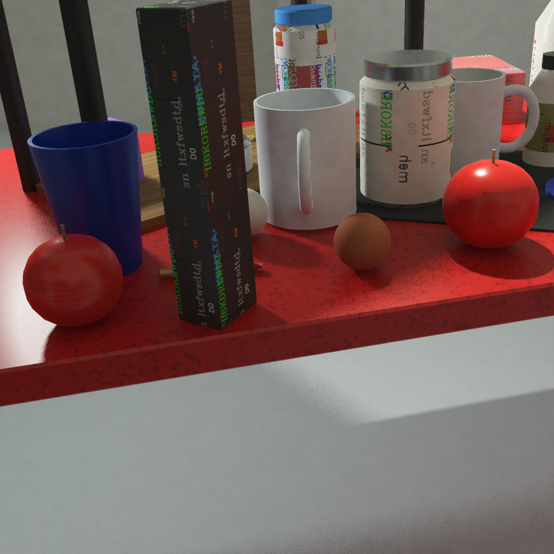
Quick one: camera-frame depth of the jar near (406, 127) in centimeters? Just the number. 59.2
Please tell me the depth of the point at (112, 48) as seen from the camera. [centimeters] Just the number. 357.8
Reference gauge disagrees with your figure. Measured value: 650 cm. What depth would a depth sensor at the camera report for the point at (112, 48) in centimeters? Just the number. 650
